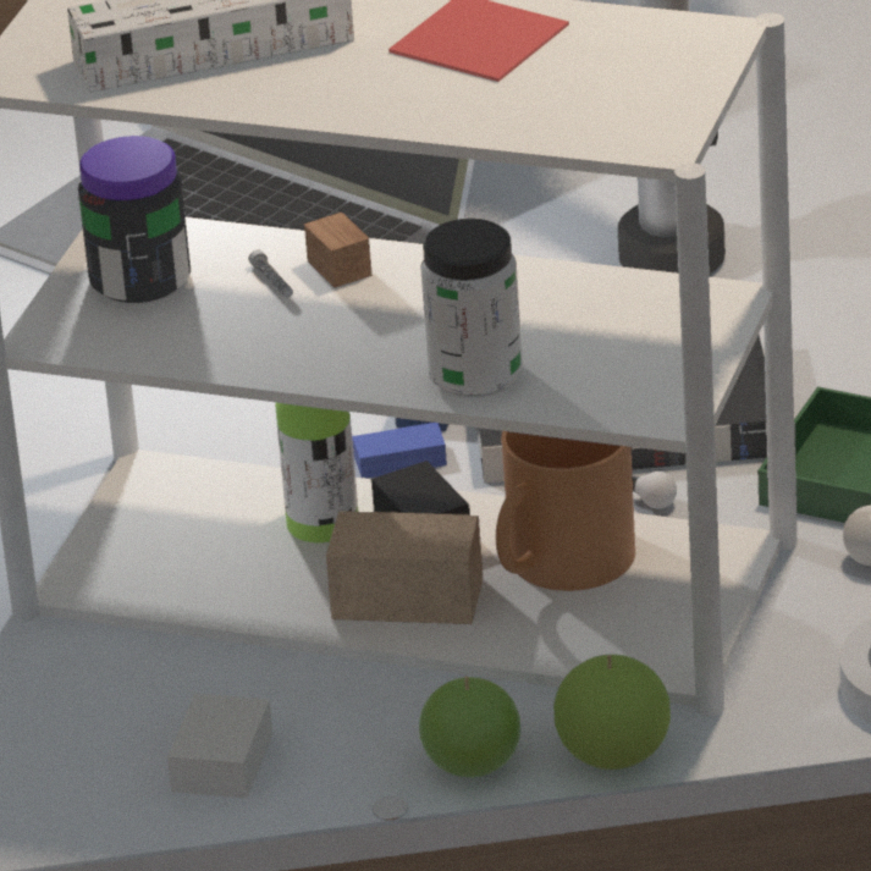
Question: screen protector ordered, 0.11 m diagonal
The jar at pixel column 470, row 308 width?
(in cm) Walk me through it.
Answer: Depth ≈ 318.2 cm
Opposite edges: (424, 311), (518, 304)
Span in the image = √((518 − 424)² + (311 − 304)²) = 94 px
Focal length ≈ 4830 px
Physical span = depth × span in the image ÷ focal length = 318.2 × 94 ÷ 4830 = 6.2 cm
